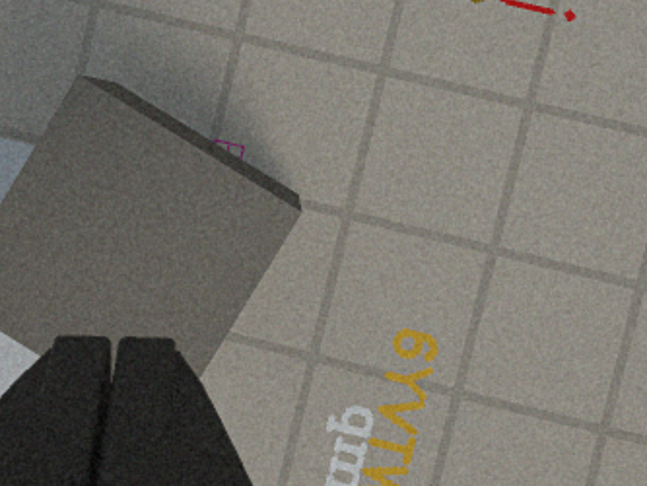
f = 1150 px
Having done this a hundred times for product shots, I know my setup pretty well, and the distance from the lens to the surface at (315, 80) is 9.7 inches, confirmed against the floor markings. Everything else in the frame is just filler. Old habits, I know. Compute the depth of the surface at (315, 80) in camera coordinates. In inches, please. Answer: 9.7 inches.
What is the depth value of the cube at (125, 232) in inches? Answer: 8 inches.
